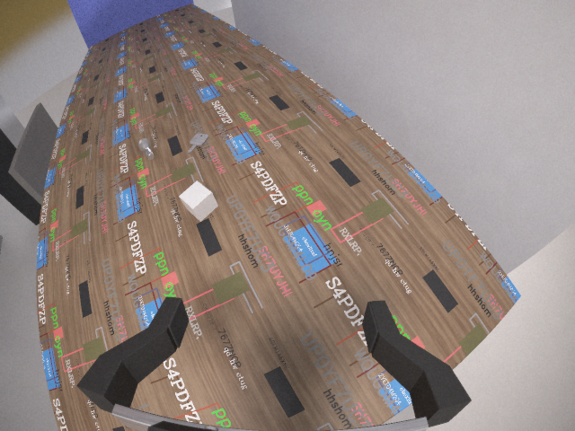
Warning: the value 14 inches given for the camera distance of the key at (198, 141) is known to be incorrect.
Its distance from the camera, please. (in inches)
17.2 inches
